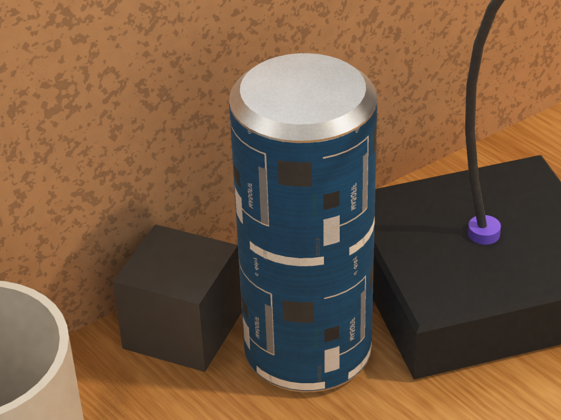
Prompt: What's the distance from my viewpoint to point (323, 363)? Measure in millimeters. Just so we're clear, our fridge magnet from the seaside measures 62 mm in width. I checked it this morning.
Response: 533 mm or so.

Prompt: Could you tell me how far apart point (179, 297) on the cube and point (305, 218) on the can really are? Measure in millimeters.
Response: approx 79 mm

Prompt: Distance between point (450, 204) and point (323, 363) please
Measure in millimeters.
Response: Estimated: 104 mm.

